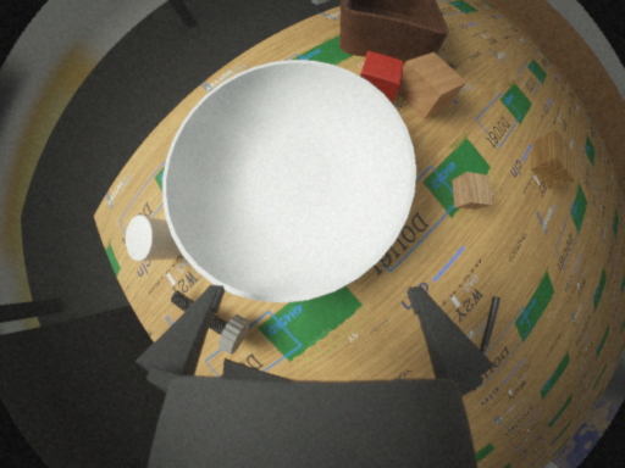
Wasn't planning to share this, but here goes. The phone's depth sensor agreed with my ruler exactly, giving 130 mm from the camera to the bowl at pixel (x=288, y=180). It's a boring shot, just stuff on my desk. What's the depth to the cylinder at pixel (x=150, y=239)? 103 mm.
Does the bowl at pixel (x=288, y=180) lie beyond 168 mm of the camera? Nope.
